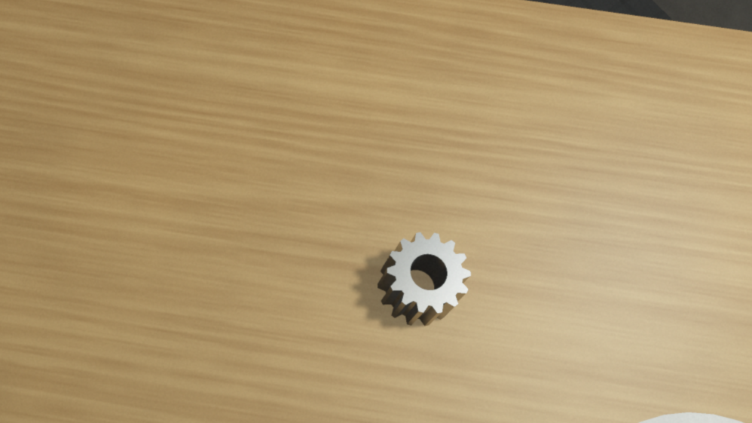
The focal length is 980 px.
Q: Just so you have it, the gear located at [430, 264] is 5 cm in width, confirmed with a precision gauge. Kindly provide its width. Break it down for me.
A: Real size = 5.0 cm (given)
Answer: 5.0 cm
